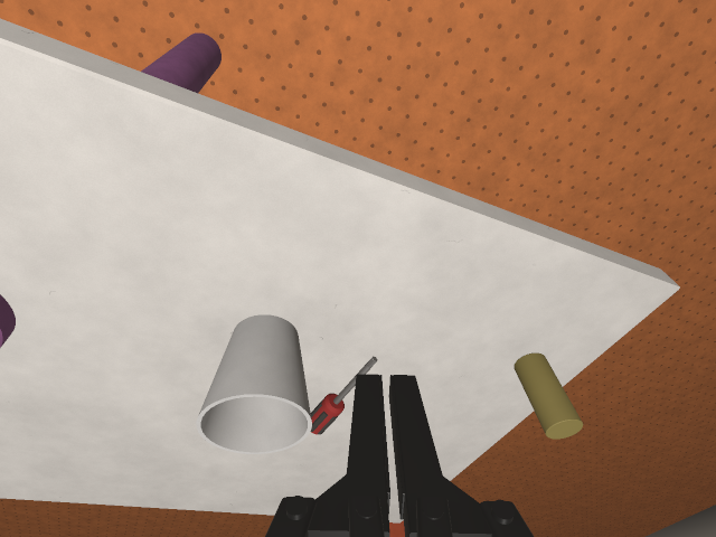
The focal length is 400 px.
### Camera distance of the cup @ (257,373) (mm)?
approximately 275mm

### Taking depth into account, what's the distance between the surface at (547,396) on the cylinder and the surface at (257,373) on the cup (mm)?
approximately 261mm

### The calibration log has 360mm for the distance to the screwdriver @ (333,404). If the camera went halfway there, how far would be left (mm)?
180mm

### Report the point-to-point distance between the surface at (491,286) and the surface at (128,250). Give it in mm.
approximately 257mm

